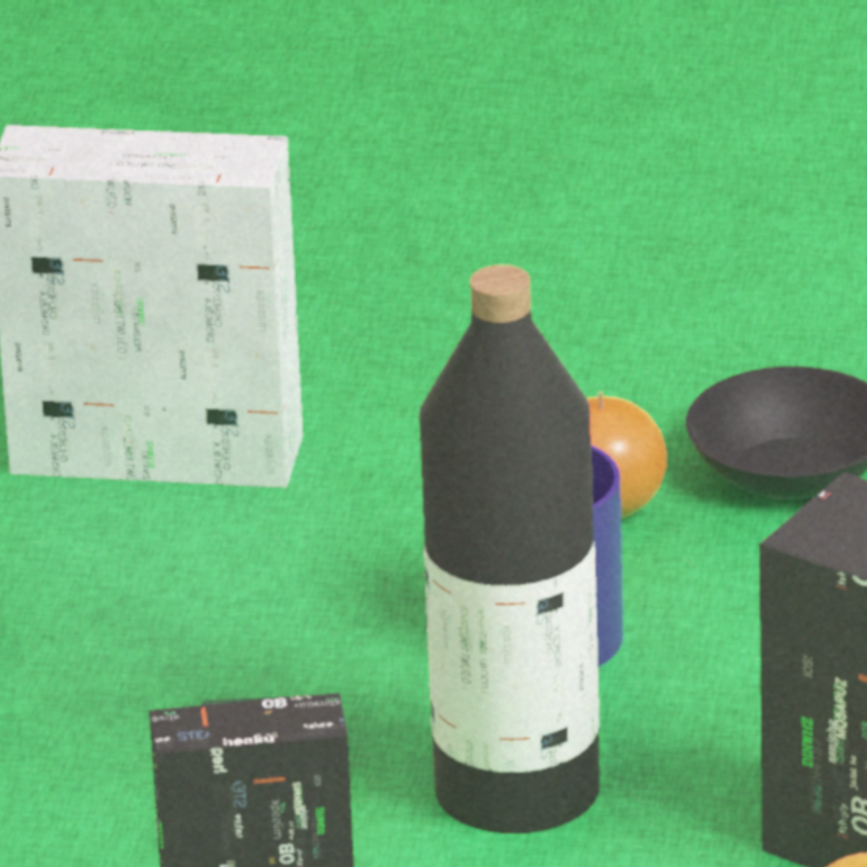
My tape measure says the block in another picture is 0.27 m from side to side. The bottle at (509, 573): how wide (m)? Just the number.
0.09
